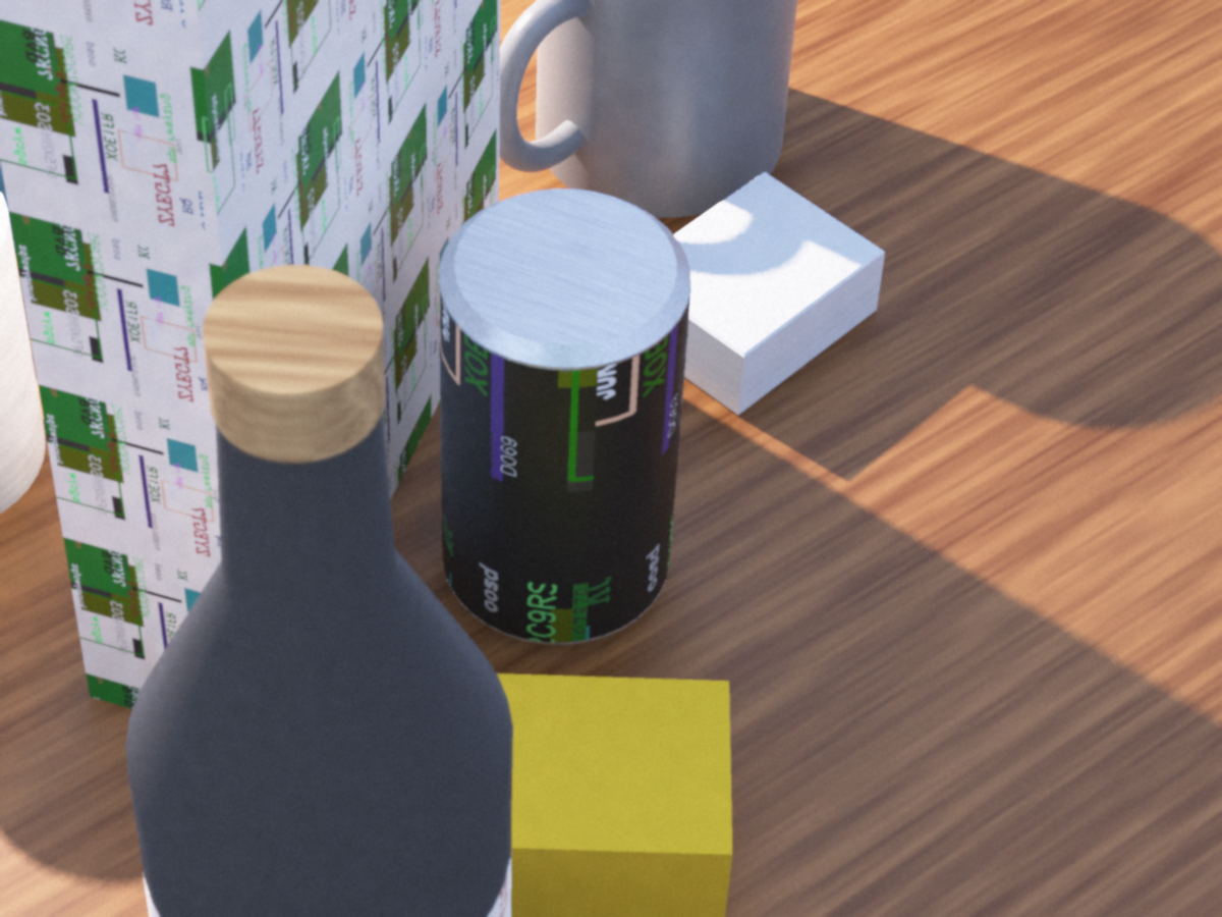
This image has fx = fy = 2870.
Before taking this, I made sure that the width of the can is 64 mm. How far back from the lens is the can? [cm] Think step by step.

Actual span = 6.4 cm, as given
Endpoints: (441, 416), (680, 416)
Span in the image = 680 - 441 = 239 px
Depth = focal length * actual span / span in the image = 2870 * 6.4 / 239 = 76.9 cm
